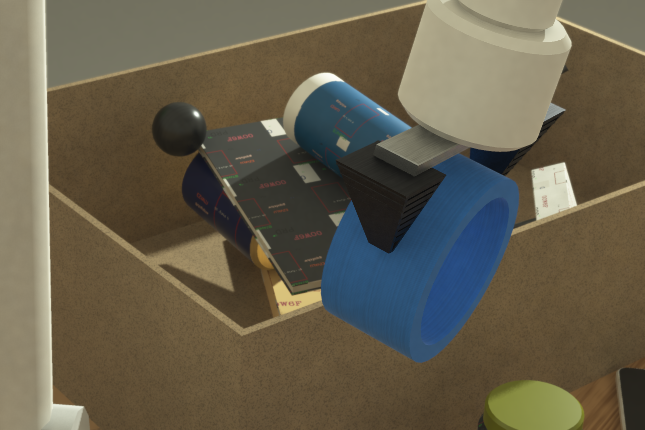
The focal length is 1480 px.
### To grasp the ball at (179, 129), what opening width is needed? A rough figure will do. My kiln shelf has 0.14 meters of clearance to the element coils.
About 0.05 meters

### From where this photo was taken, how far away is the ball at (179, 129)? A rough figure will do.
About 1.24 meters

